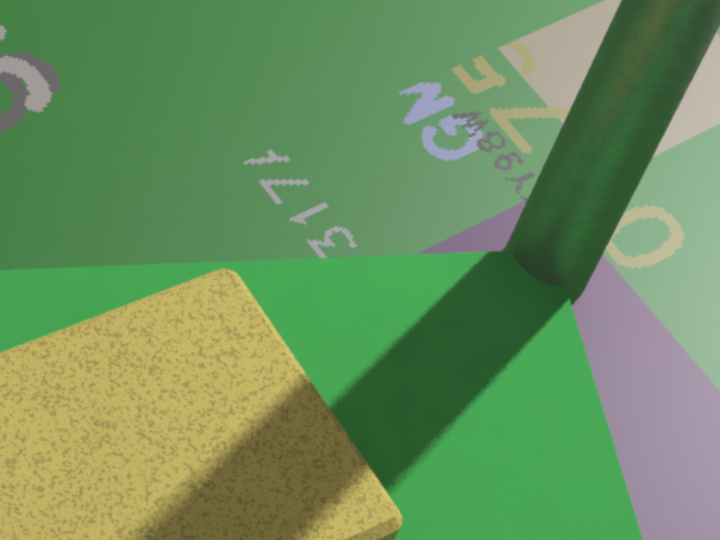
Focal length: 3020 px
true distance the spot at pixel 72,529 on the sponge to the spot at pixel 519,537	11 cm
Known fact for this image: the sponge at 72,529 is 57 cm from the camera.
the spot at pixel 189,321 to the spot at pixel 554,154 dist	10 cm
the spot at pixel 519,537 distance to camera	63 cm
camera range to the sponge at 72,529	57 cm
